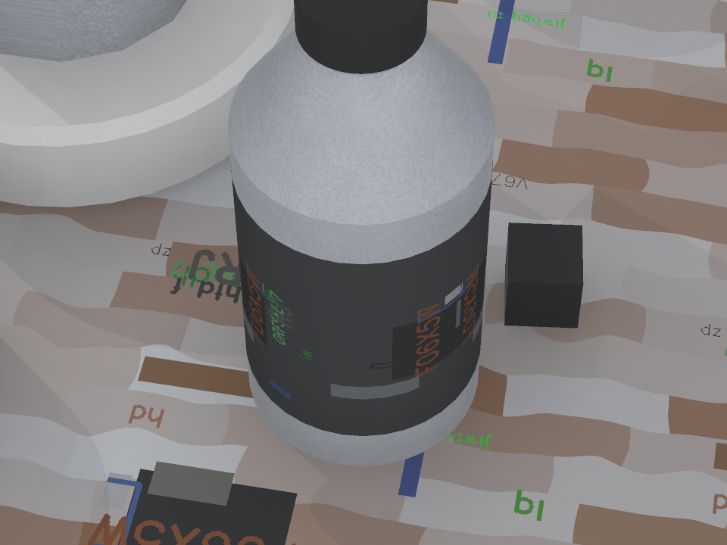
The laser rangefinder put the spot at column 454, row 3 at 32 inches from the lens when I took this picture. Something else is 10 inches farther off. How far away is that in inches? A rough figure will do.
42 inches
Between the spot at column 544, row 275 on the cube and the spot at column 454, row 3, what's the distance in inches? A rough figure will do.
6 inches
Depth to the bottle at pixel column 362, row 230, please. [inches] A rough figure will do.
23 inches
